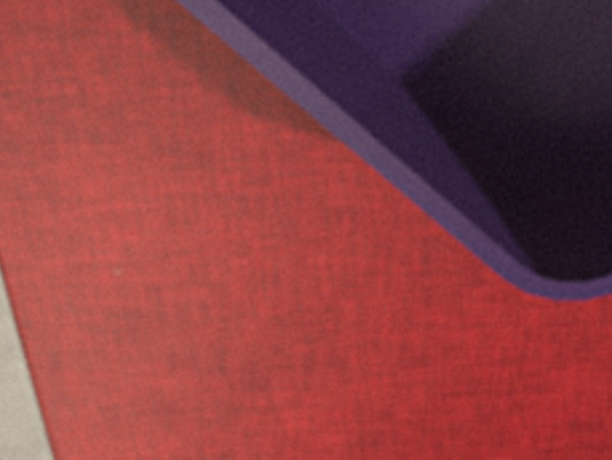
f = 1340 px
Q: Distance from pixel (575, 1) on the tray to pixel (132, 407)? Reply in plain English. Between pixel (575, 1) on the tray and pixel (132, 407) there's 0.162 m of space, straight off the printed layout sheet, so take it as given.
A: Based on your figure, 0.162 m.
